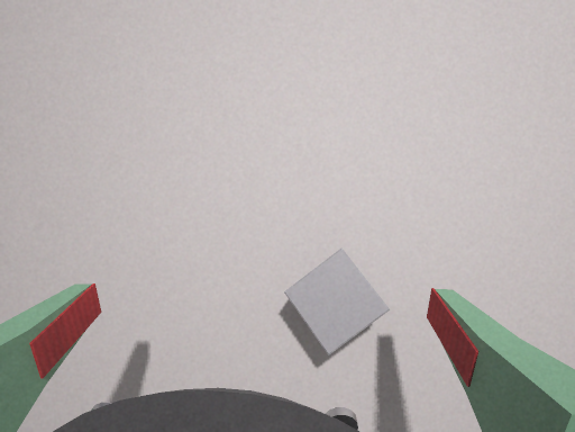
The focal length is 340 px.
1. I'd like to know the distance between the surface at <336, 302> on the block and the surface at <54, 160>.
About 20.1cm
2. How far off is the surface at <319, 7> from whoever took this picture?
About 19.4cm
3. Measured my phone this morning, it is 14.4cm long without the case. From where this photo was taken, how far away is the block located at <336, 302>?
About 13.8cm
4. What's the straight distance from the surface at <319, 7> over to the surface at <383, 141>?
About 9cm
